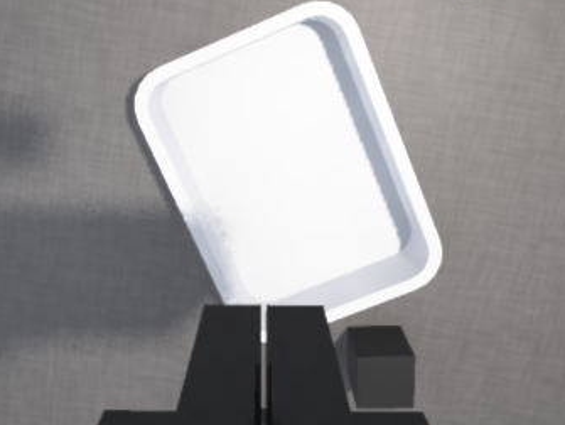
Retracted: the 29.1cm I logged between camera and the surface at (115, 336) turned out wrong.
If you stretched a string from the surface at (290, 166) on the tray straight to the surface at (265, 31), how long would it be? approximately 10.3cm
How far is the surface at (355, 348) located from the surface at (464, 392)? approximately 11.2cm
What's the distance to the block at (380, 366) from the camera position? approximately 36cm
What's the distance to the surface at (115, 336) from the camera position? approximately 39.3cm
